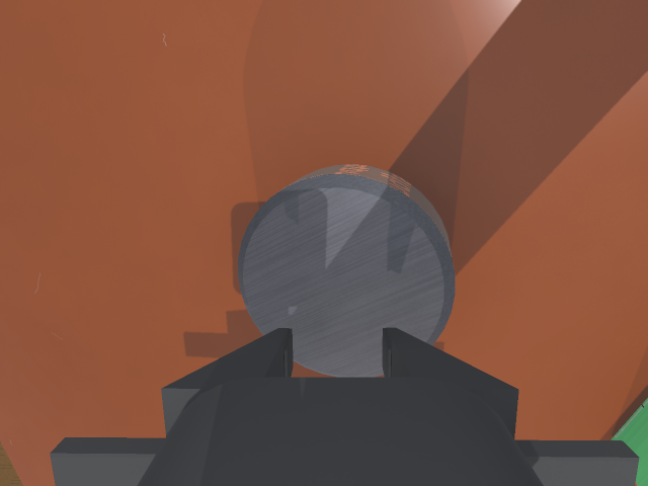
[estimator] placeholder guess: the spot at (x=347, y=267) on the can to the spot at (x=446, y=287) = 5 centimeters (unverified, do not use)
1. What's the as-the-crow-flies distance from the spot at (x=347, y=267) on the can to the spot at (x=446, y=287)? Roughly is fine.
4 centimeters
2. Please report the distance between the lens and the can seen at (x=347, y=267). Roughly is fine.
15 centimeters
